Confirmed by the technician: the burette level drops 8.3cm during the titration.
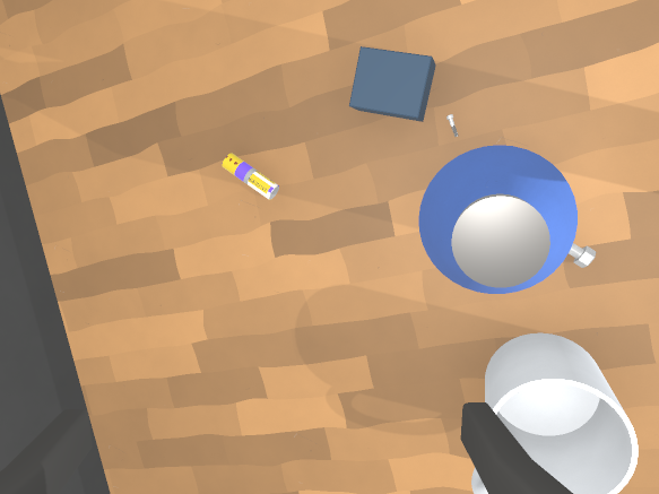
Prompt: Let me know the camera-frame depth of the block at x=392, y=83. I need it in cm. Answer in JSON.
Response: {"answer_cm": 33.9}

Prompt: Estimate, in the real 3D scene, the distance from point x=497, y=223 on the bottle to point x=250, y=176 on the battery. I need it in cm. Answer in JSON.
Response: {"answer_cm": 27.3}

